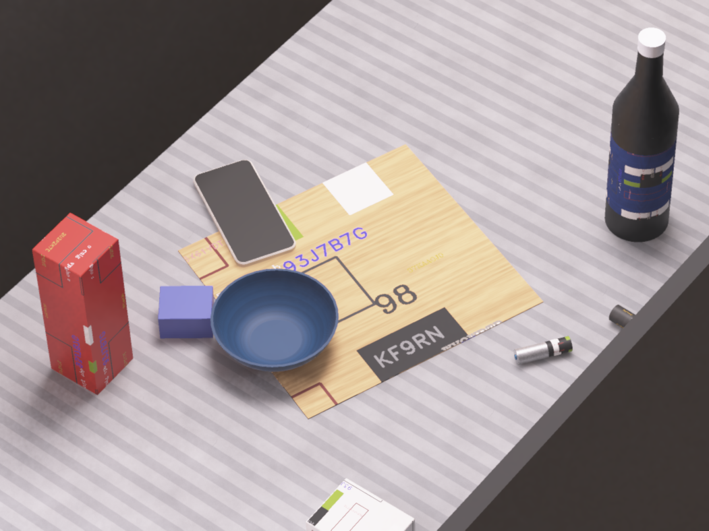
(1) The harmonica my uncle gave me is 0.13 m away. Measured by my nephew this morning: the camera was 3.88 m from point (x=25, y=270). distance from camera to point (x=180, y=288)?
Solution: 3.36 m.
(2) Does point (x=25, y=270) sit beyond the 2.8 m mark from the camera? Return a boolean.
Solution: True
